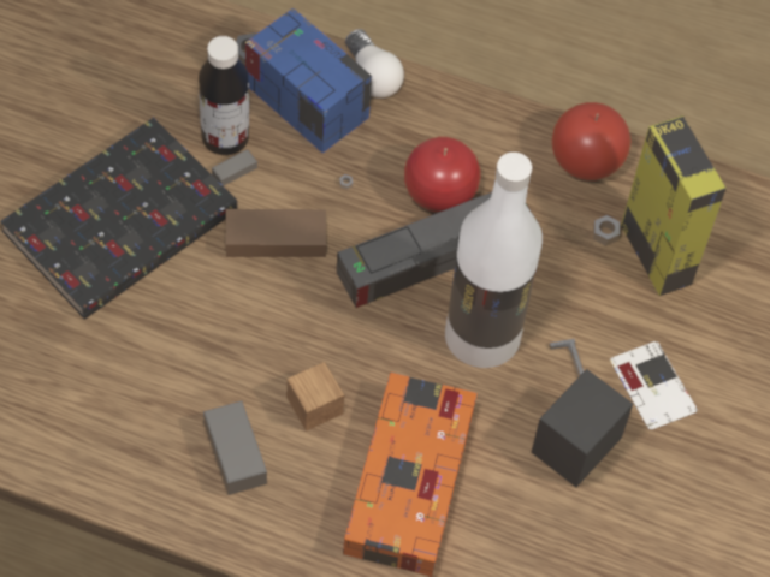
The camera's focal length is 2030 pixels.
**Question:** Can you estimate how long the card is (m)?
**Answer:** 0.08

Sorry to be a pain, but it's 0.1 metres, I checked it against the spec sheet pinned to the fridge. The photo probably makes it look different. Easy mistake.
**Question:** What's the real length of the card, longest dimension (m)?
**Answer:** 0.1

